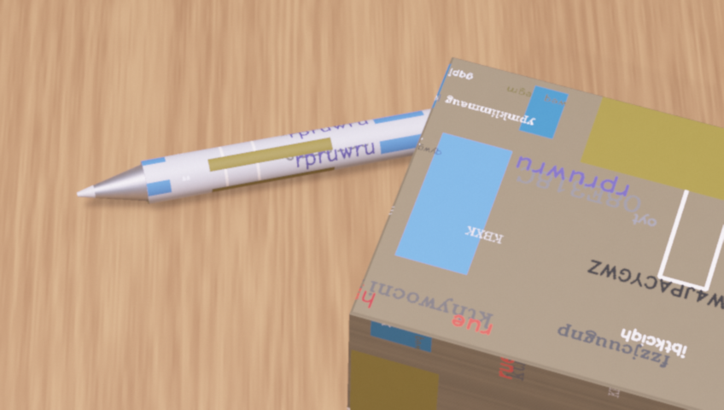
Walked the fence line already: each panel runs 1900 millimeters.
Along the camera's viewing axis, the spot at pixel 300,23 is 868 millimeters out.
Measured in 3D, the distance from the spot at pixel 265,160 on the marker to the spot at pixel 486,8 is 104 millimeters.
